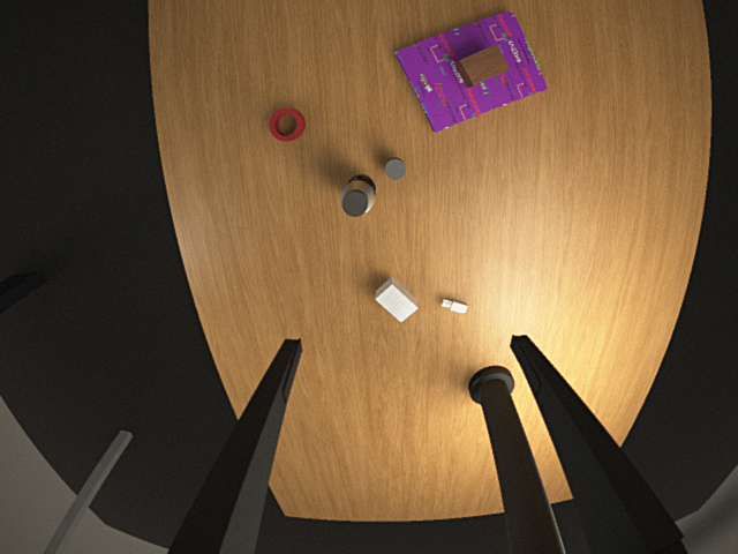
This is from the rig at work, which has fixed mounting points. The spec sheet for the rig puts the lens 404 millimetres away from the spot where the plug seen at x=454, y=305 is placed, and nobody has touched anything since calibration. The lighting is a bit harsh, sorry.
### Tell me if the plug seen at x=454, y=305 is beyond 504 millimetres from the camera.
Nope.

